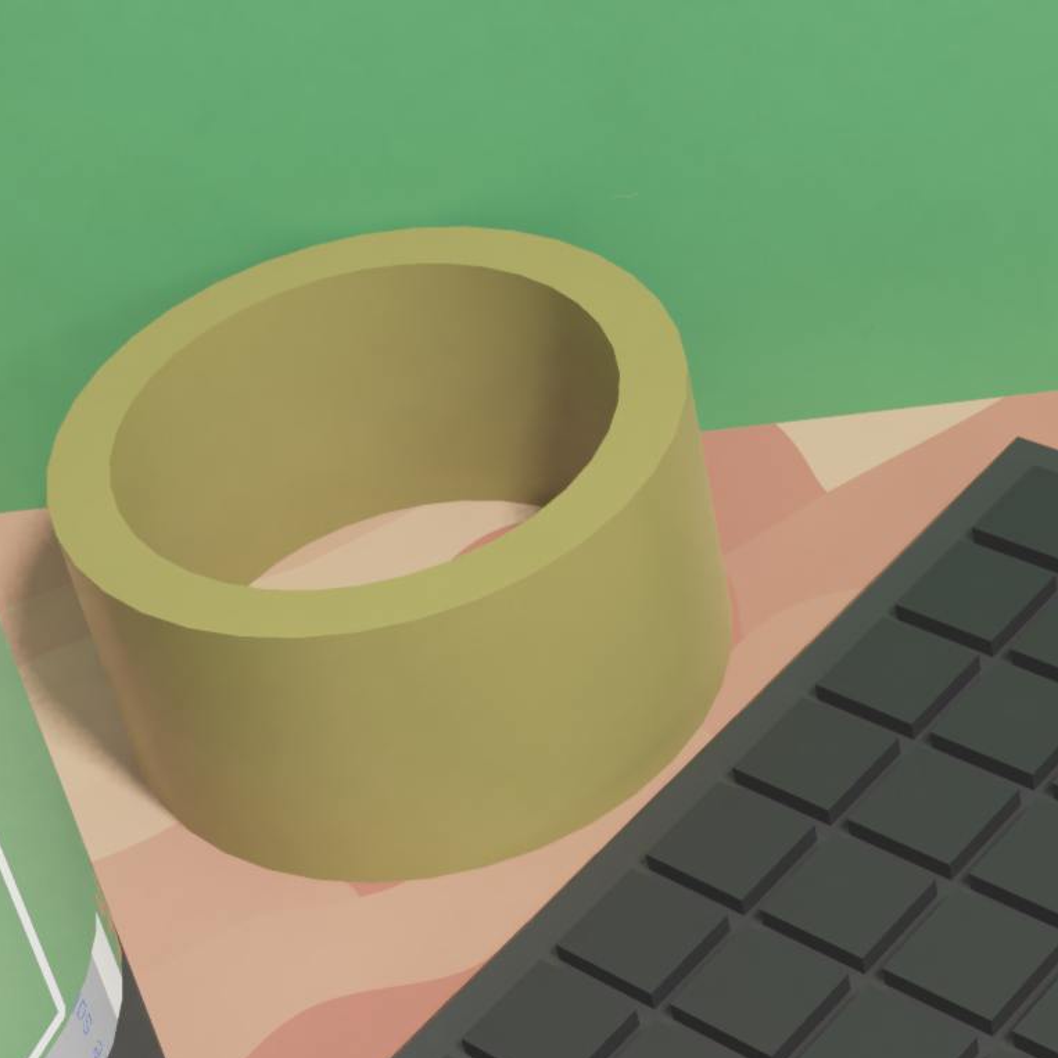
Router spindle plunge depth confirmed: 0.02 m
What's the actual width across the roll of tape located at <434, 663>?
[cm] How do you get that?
Distance ≈ 43.8 cm
Edges: (99, 652), (703, 460)
Apparent size = √((703 - 99)² + (652 - 460)²) = 634 px
Focal length ≈ 3050 px
Real size = distance × apparent size / focal length = 43.8 × 634 / 3050 = 9.1 cm
